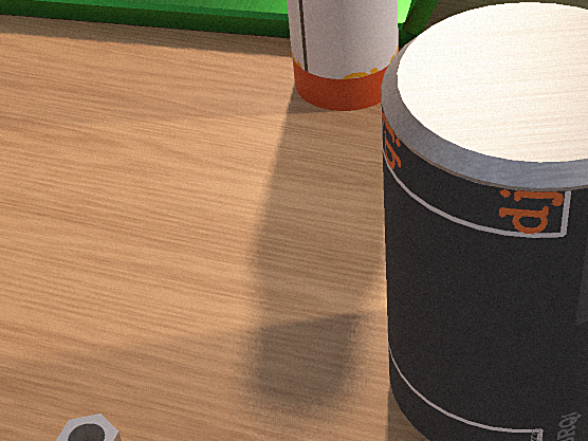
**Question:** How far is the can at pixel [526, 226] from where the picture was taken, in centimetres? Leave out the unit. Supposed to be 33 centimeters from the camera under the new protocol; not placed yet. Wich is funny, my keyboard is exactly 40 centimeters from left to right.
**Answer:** 26

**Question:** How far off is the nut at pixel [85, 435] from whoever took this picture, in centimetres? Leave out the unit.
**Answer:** 34

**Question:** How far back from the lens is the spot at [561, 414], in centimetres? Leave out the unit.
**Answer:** 30

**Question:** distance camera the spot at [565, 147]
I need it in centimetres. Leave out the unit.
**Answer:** 25

